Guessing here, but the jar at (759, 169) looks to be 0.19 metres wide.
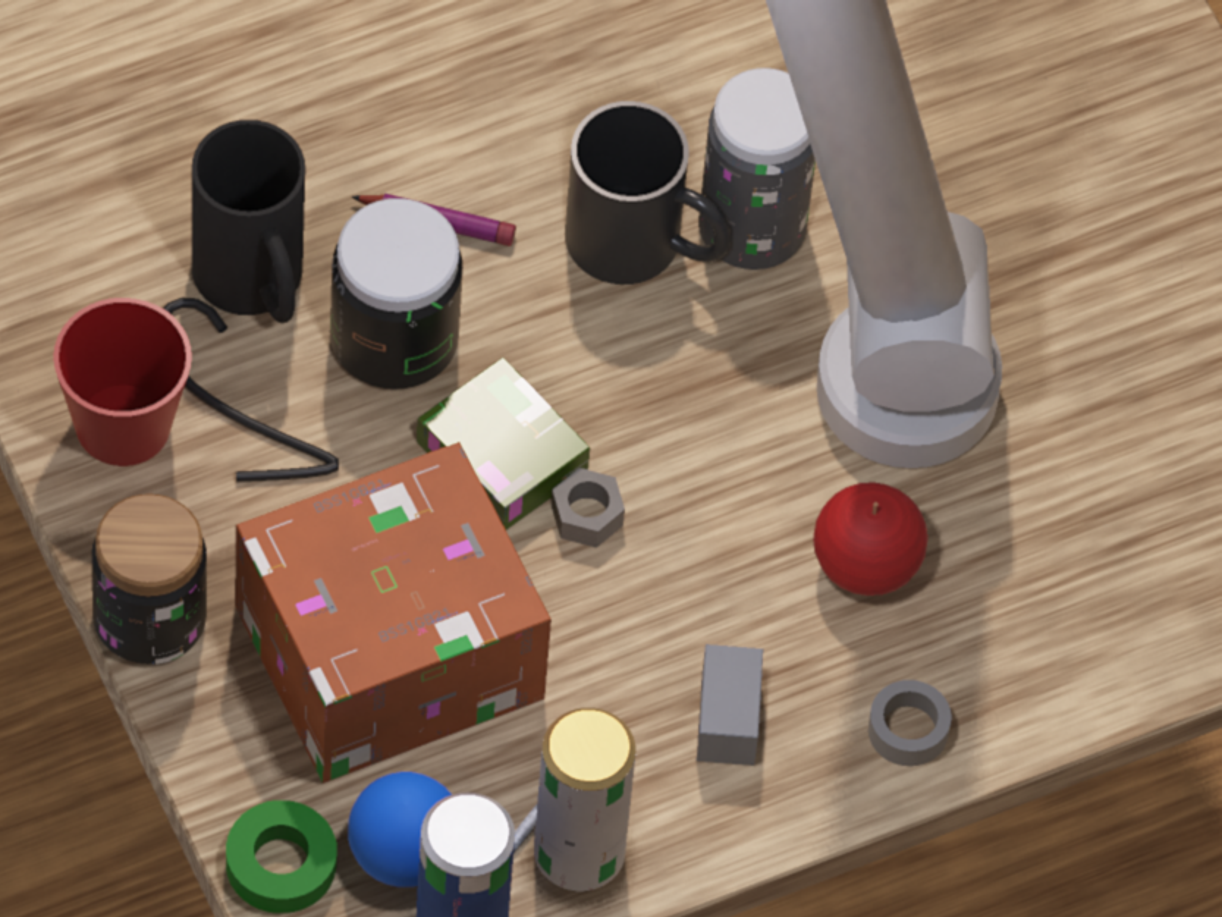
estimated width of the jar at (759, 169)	0.07 metres
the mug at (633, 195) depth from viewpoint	4.94 metres
